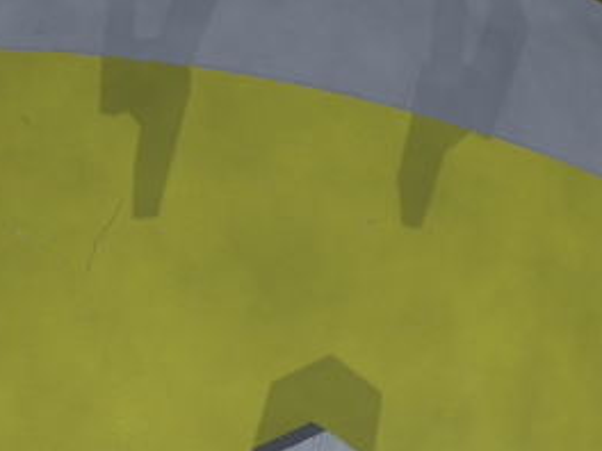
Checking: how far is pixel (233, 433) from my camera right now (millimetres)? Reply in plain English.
Somewhere near 168 millimetres.

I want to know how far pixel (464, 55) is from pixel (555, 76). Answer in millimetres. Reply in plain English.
roughly 49 millimetres

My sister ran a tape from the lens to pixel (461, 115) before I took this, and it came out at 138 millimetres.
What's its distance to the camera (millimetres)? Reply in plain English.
The answer is 138 millimetres.

